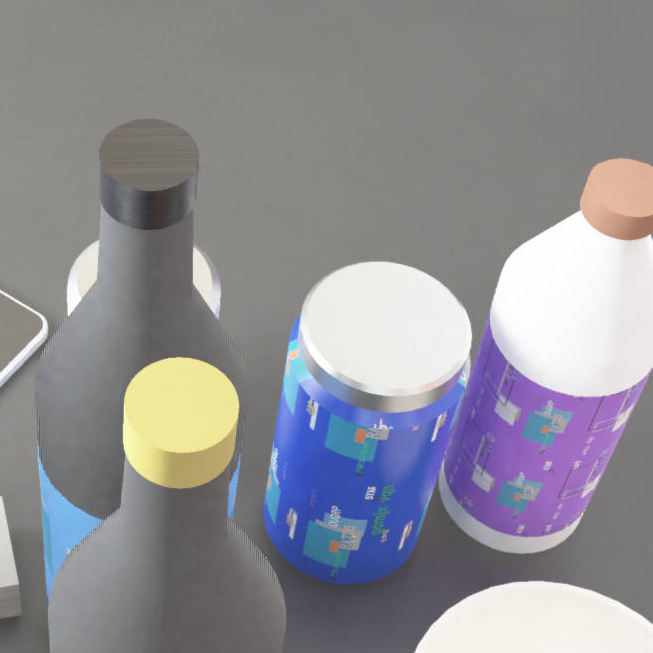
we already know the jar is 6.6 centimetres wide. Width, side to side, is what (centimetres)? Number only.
6.6
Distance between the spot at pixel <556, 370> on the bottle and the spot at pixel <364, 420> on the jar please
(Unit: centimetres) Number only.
7.6
